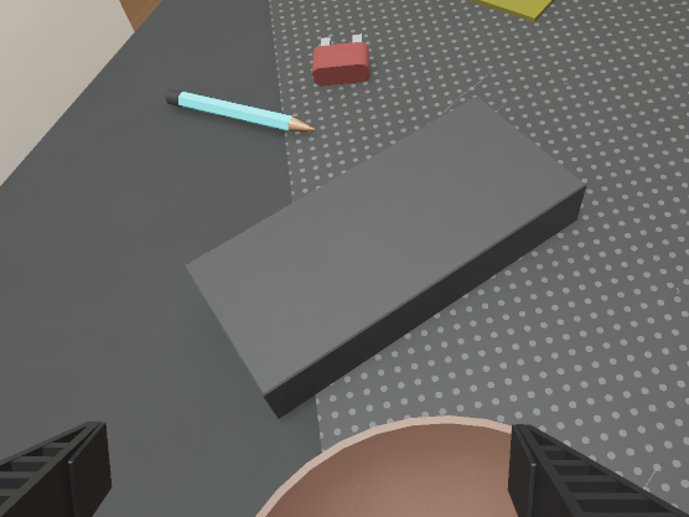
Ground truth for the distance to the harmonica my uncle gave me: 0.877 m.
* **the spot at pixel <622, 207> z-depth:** 0.332 m
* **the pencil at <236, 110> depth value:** 0.404 m
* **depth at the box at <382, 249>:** 0.302 m
